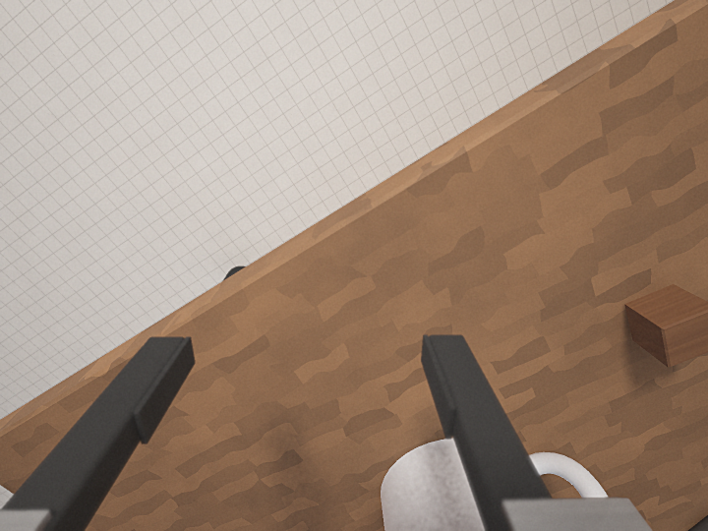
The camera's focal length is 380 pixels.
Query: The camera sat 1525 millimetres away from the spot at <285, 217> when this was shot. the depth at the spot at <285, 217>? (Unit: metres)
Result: 1.525 m.
